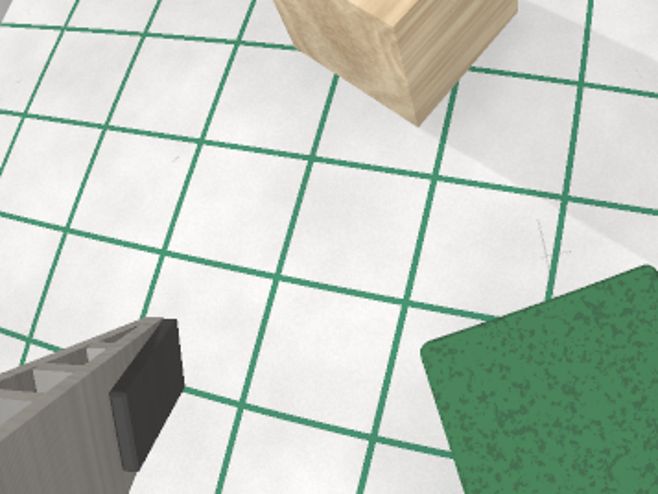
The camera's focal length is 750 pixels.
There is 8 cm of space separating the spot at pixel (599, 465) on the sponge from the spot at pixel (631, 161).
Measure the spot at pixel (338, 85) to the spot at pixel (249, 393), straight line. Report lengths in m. 0.085
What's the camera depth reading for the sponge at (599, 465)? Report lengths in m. 0.131
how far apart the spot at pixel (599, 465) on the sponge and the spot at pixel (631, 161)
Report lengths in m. 0.08
